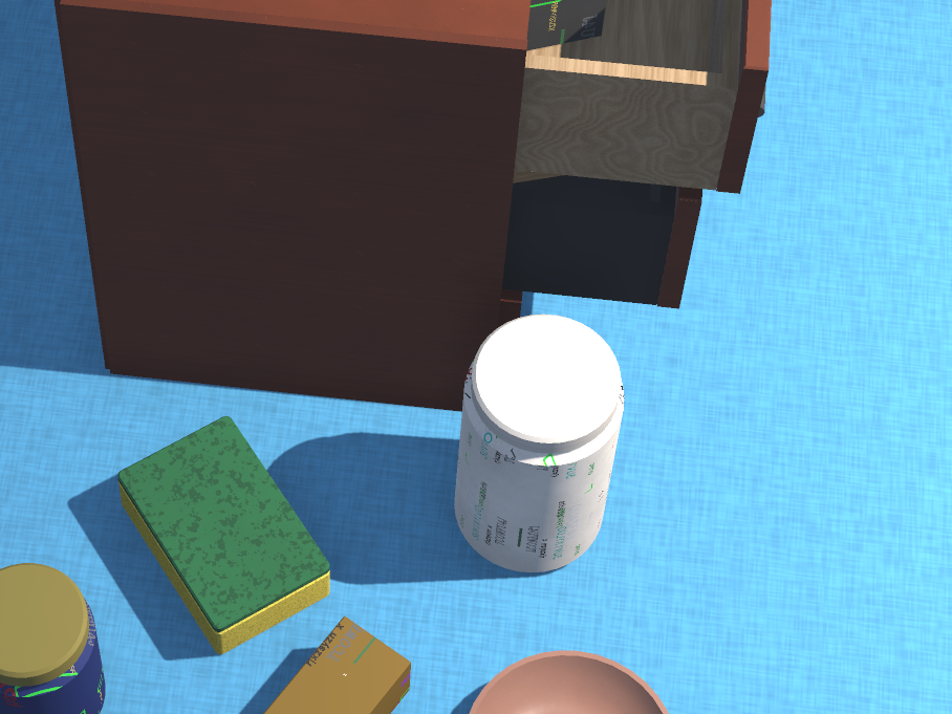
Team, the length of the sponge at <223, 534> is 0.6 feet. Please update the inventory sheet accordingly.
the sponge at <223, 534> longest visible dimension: 0.6 feet
